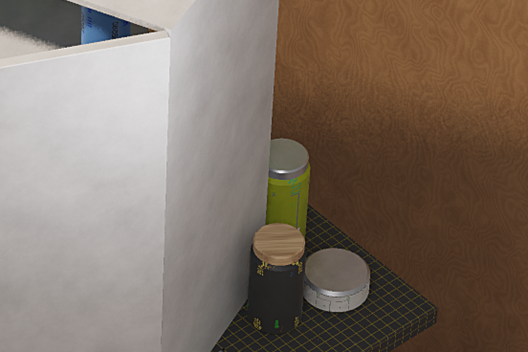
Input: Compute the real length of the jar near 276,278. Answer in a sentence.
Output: I make the jar near 276,278 about 0.14 m.
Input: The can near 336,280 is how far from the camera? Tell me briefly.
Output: Roughly 3.3 m.
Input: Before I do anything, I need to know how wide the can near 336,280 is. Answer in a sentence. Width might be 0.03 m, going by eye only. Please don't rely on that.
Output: It's about 0.08 m across.
